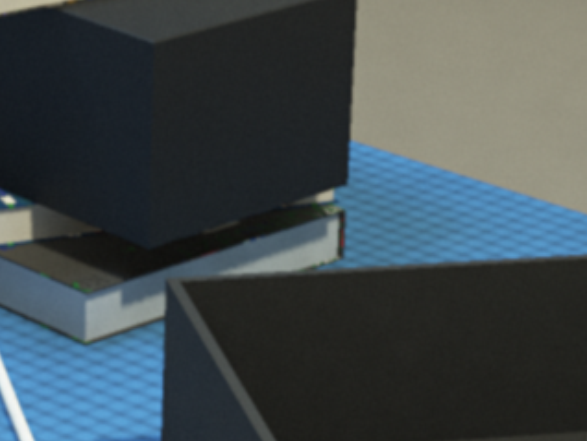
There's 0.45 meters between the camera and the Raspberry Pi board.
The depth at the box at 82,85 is 1.42 meters.
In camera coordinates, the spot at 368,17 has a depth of 4.17 meters.
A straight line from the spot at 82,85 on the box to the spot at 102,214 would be 0.05 meters long.
